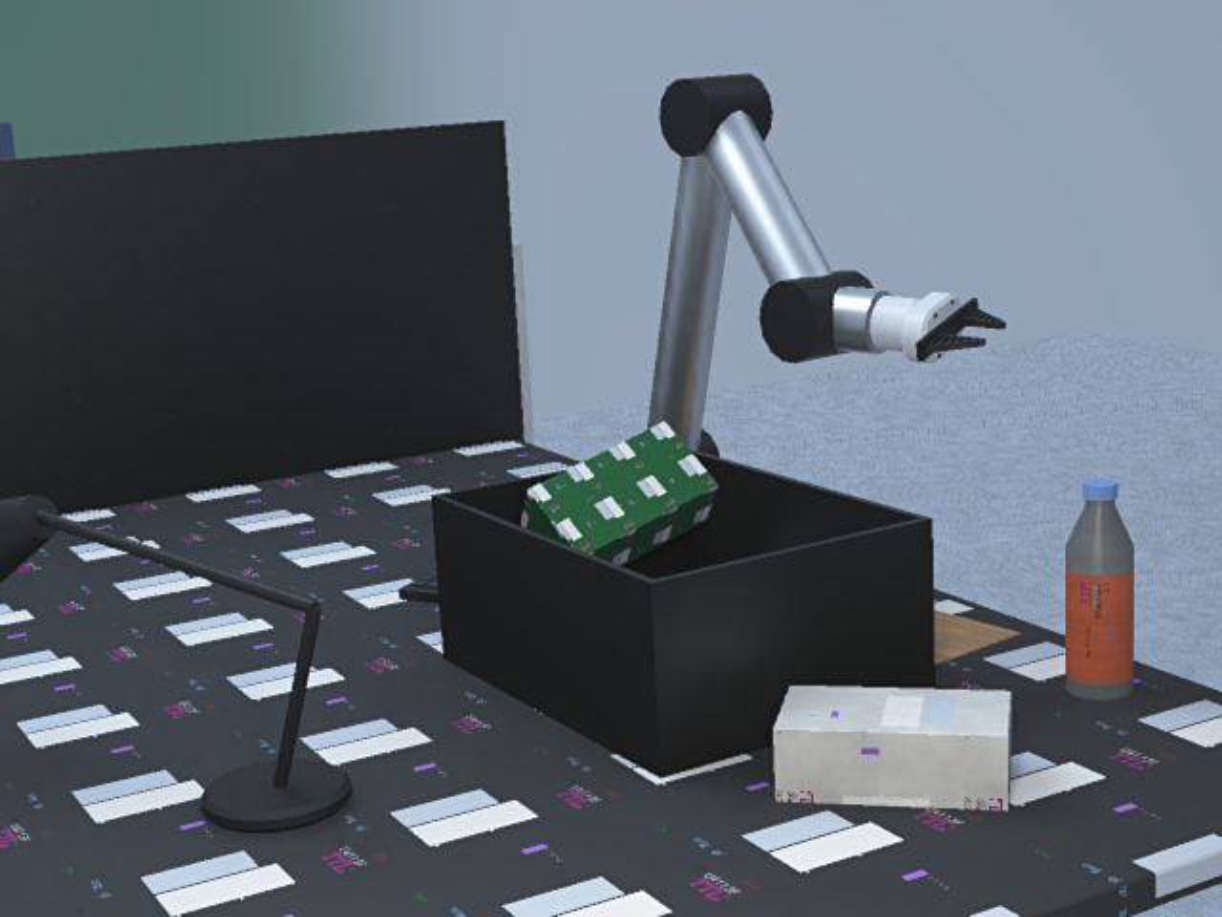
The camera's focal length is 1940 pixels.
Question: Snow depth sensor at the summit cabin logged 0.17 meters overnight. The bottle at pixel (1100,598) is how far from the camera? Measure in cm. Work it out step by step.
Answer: True span ≈ 5.8 cm
Edges: (1066, 589), (1133, 589)
Span in the image = 1133 − 1066 = 67 px
Distance = focal length × true span ÷ span in the image = 1940 × 5.8 ÷ 67 = 167.9 cm
